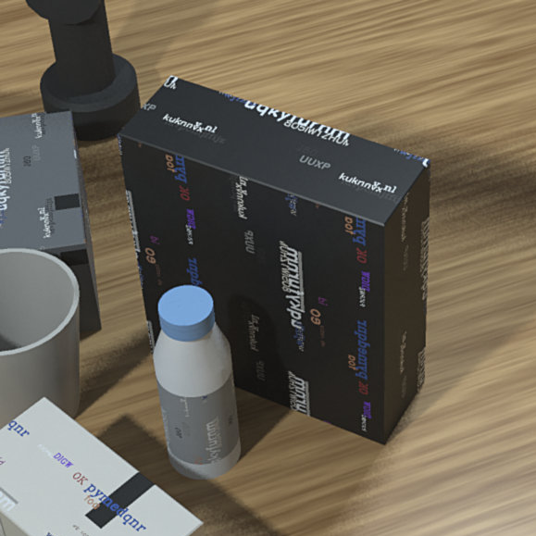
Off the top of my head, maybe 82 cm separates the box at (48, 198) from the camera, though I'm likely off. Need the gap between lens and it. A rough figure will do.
The depth is 101 cm.
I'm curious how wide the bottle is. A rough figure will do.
About 4 cm across.
